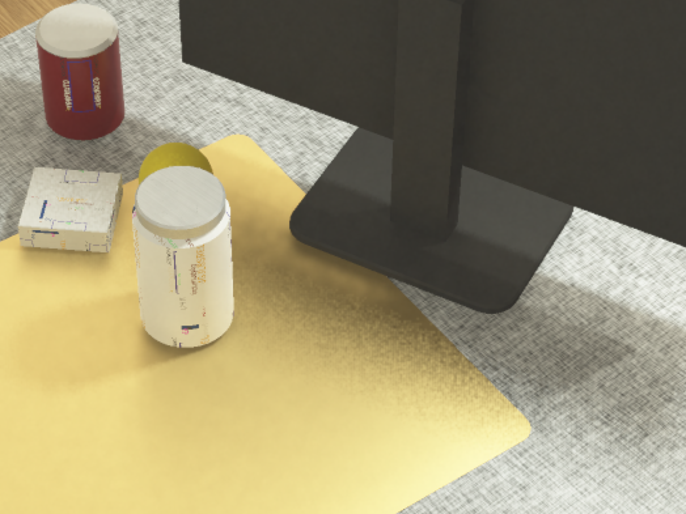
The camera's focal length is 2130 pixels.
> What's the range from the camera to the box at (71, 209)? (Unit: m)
approx. 1.9 meters
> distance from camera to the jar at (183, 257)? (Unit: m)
approx. 1.7 meters
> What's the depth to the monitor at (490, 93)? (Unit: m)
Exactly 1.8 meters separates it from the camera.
1.8 meters
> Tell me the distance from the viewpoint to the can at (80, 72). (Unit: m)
approx. 1.9 meters
